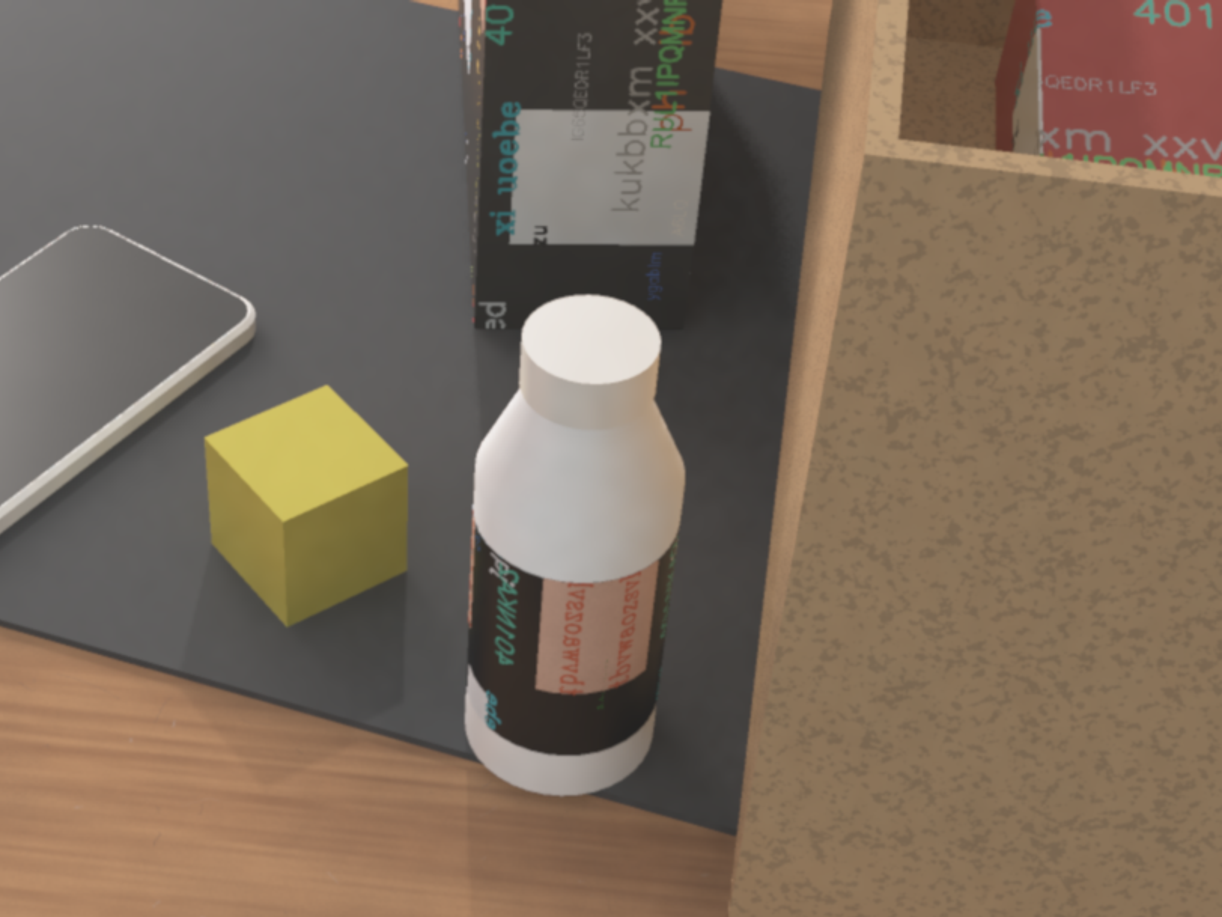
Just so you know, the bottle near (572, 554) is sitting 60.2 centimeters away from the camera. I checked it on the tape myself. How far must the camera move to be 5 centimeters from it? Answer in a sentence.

That comes to 55.2 centimeters.

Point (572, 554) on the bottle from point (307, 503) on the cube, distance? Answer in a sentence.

It comes to 11.3 centimeters.

